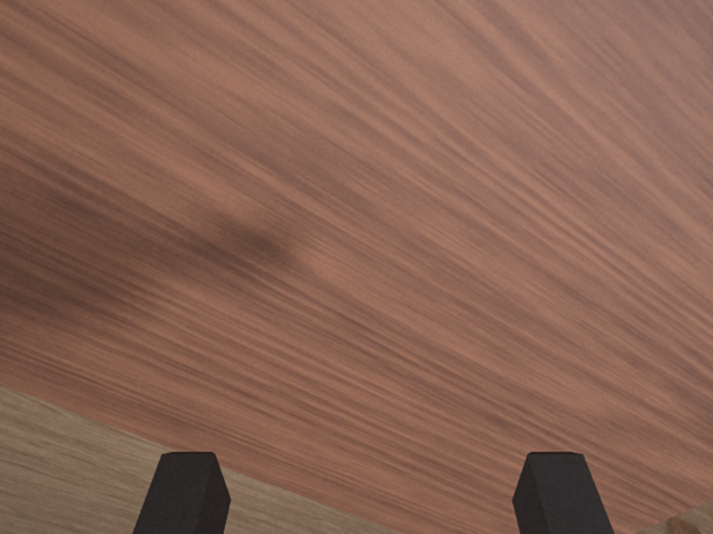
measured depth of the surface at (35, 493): 1.98 m
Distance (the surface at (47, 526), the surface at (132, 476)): 0.67 m
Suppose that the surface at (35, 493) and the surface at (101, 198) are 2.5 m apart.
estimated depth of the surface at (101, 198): 0.21 m
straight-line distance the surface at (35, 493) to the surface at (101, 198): 2.5 m
